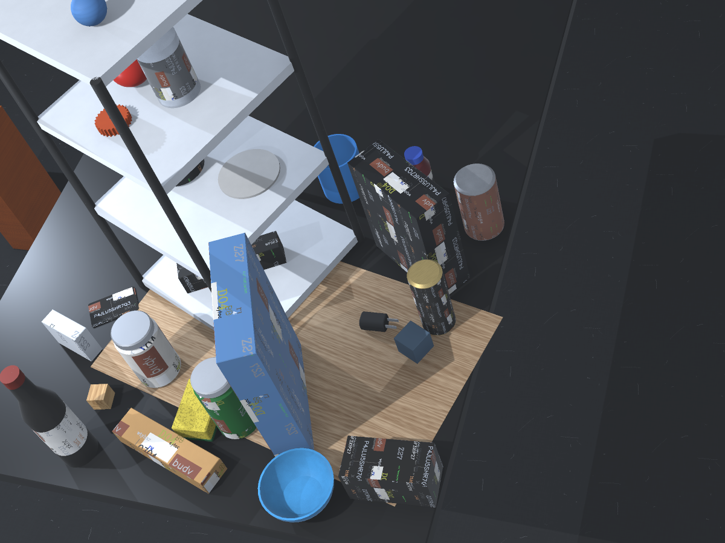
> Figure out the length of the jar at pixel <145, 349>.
0.14 m
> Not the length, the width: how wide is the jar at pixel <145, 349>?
0.07 m
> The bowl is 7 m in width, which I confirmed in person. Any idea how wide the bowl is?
About 0.11 m, going by the photo. Is 7 m a typo?
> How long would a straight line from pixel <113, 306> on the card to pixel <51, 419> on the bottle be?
0.32 m
